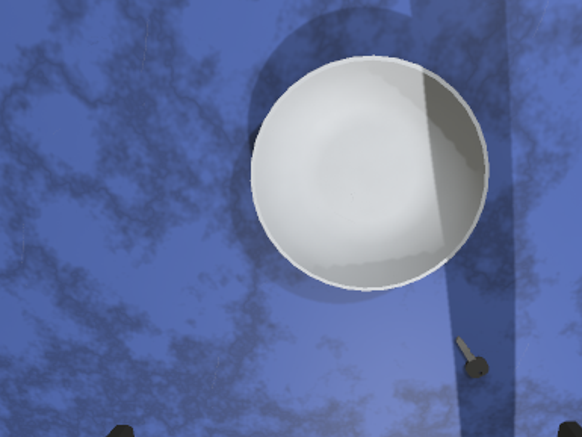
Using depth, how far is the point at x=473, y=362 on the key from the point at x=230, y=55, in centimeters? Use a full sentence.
The distance from the point at x=473, y=362 on the key to the point at x=230, y=55 is 35.2 cm.

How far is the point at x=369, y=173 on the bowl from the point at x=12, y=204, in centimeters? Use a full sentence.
In the real scene, the point at x=369, y=173 on the bowl and the point at x=12, y=204 are separated by 31.8 cm, point to point.

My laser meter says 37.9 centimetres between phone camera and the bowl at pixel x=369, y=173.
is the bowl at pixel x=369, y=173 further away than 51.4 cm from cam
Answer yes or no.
No.

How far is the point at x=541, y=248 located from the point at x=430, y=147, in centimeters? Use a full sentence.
Measured in 3D, the distance from the point at x=541, y=248 to the point at x=430, y=147 is 13.9 cm.

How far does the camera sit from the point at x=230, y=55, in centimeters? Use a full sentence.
The range from the camera to the point at x=230, y=55 is 37.1 cm.

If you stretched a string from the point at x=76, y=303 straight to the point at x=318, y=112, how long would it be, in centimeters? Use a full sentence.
As the crow flies, the point at x=76, y=303 to the point at x=318, y=112 is 29.7 cm.

